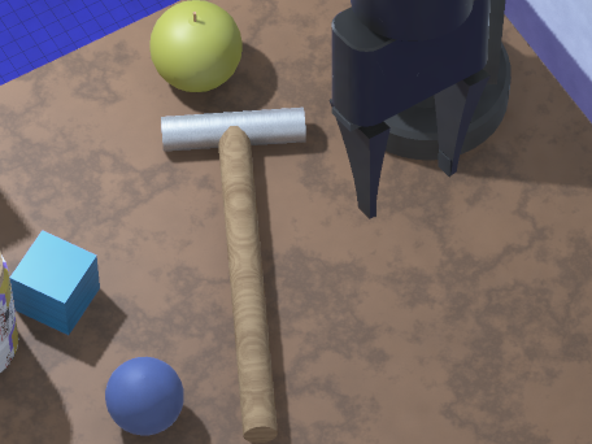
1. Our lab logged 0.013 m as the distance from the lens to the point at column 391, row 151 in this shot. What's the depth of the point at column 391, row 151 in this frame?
0.013 m can't be right. It looks like about 2.14 m.
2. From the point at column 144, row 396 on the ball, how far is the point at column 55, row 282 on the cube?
0.12 m
